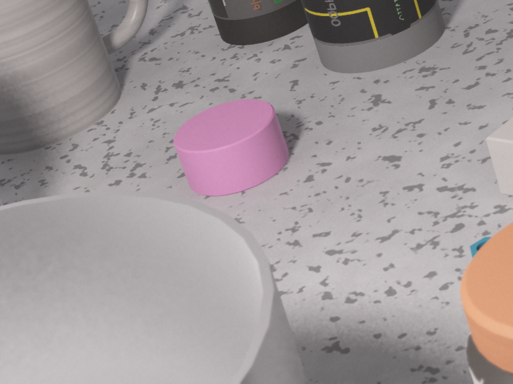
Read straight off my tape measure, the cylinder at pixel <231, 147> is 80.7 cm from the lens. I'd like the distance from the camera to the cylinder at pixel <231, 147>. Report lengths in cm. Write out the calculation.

Depth ≈ 80.7 cm, as given
No estimate is needed, so the answer is 80.7 cm.
